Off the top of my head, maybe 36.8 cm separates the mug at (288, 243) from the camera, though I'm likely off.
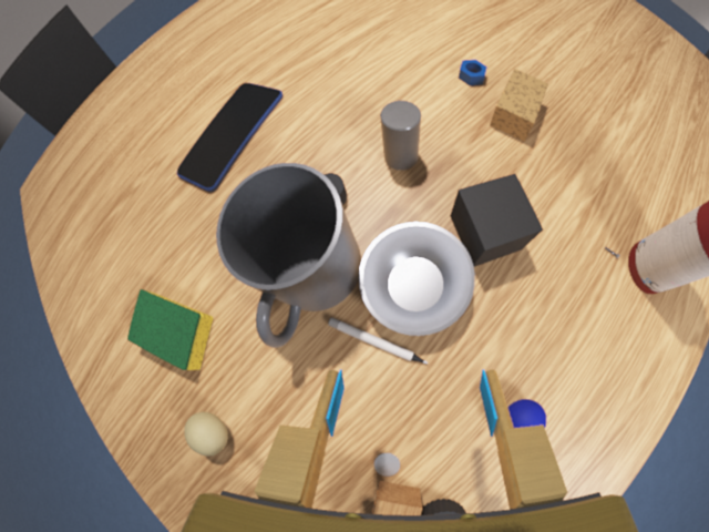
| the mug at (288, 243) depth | 32.4 cm |
